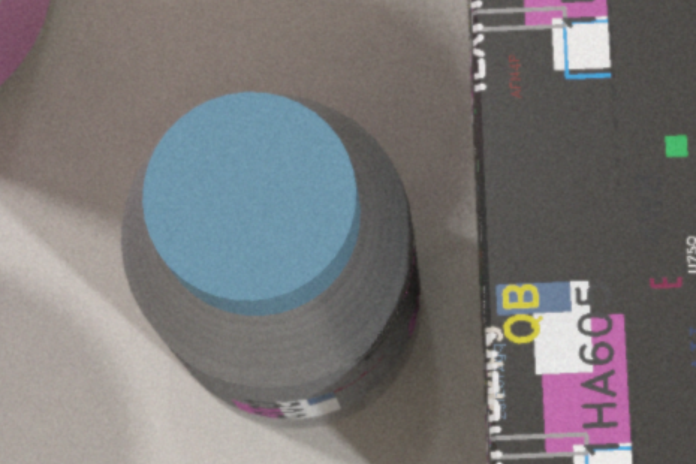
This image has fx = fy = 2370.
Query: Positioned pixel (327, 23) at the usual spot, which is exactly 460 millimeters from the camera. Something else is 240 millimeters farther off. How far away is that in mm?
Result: 700 millimeters
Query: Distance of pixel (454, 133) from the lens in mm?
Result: 454 millimeters
